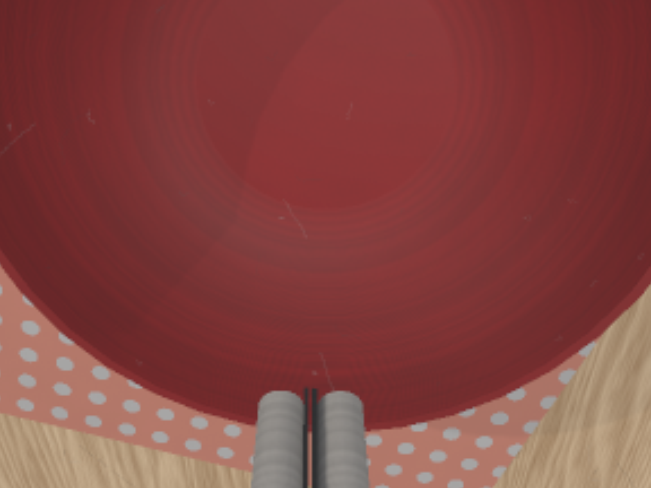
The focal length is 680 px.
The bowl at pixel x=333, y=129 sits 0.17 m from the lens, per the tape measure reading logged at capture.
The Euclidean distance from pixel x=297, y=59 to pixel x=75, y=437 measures 0.157 m.
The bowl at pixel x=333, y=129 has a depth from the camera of 0.17 m.
